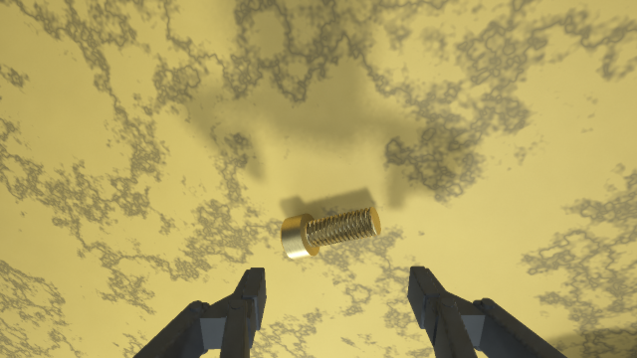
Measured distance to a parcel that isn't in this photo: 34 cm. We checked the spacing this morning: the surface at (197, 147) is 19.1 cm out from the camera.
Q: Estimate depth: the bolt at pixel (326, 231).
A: Roughly 17.6 cm
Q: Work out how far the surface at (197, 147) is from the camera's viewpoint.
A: 19.1 cm
